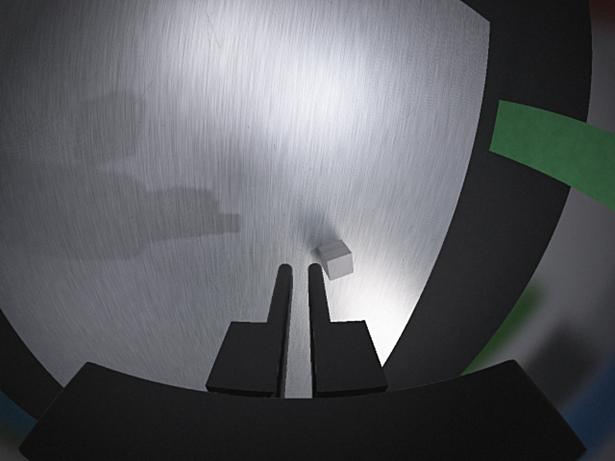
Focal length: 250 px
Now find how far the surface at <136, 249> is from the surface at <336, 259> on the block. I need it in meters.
Close to 0.192 meters.
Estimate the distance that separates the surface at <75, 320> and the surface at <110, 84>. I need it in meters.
The distance is about 0.279 meters.
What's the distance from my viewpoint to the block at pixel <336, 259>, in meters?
That's 0.237 meters.
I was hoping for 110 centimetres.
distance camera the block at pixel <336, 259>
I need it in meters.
Looks like 0.237 meters.
